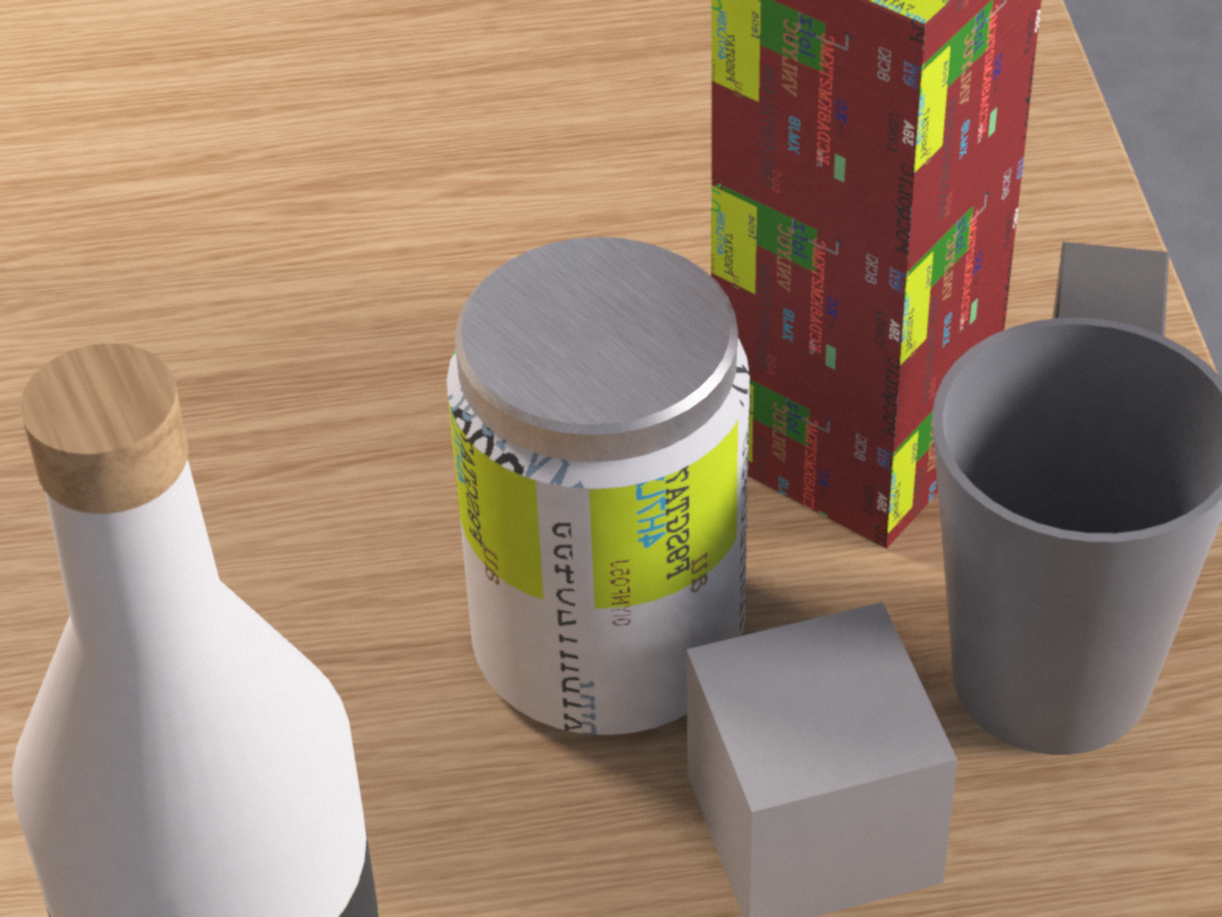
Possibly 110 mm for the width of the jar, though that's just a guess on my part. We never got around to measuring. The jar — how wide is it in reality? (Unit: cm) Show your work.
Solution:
Distance ≈ 79.0 cm
Endpoints: (456, 485), (746, 485)
Size in pixels = 746 - 456 = 290 px
Focal length ≈ 2700 px
Real size = distance · size in pixels / focal length = 79.0 · 290 / 2700 = 8.5 cm
